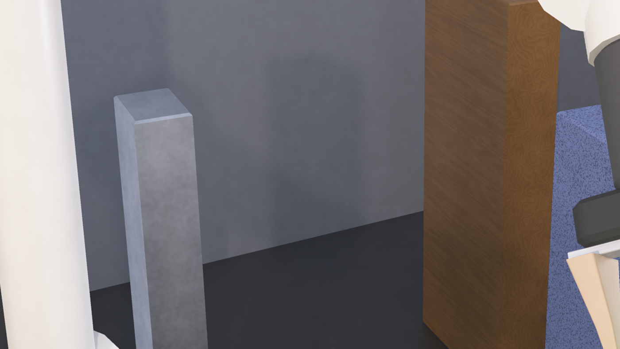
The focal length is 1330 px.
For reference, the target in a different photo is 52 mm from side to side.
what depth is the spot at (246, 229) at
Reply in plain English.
Approximately 3763 mm.
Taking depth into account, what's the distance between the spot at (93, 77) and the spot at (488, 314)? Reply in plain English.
Roughly 1171 mm.
